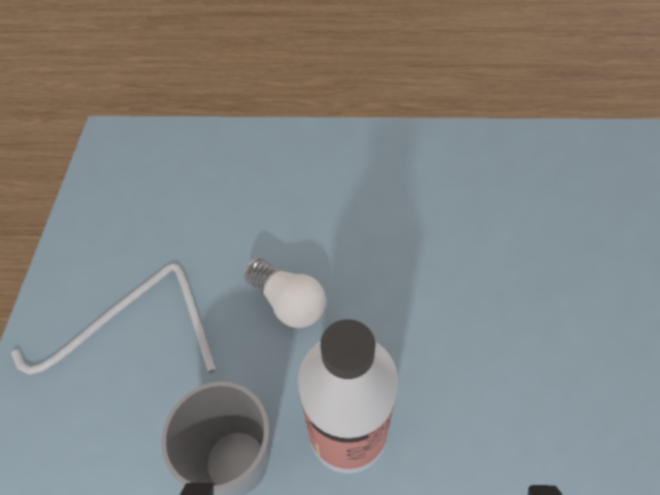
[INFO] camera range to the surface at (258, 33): 185.8 cm.
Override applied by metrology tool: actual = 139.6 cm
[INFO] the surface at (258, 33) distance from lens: 139.6 cm.
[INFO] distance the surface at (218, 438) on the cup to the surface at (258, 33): 125.6 cm.
